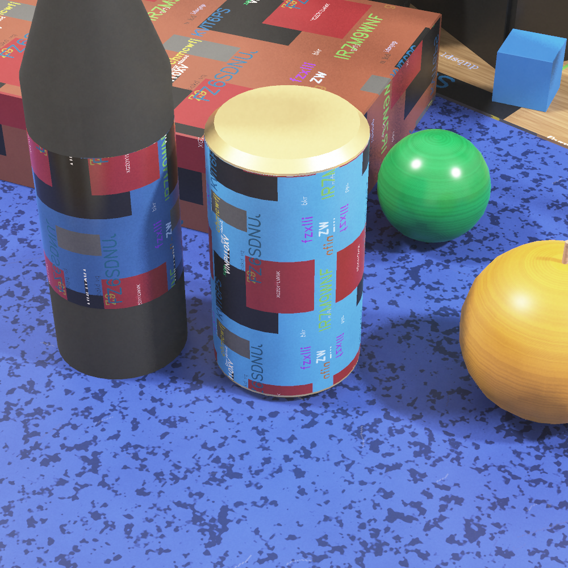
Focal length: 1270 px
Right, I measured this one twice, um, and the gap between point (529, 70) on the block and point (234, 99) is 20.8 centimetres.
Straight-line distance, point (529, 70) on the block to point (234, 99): 20.8 centimetres.
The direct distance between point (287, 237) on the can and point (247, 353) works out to 4.9 centimetres.
